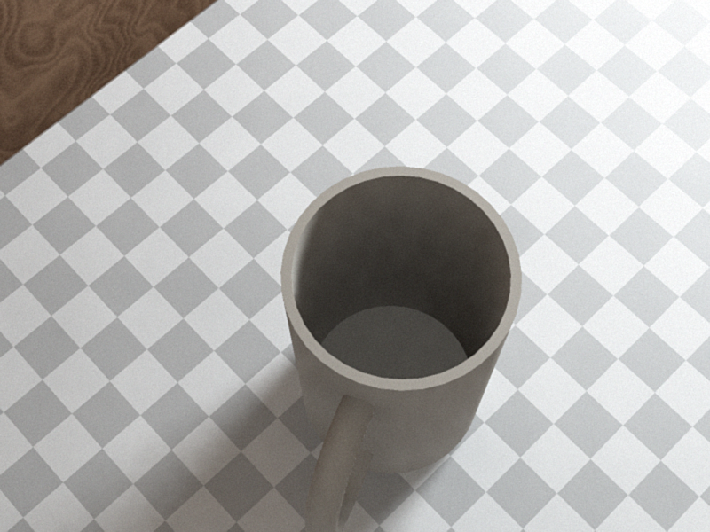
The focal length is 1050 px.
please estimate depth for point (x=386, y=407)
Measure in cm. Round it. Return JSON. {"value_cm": 29}
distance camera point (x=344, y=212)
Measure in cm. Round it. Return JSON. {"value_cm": 31}
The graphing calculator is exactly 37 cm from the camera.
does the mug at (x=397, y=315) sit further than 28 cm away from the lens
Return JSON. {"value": true}
